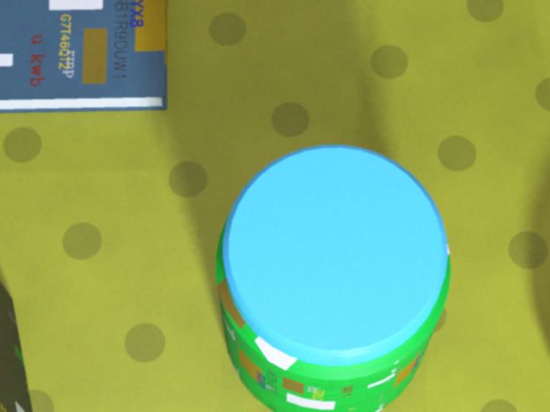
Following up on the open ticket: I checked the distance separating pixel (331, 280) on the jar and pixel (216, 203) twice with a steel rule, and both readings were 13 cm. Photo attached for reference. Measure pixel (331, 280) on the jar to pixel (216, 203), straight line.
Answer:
13 cm.
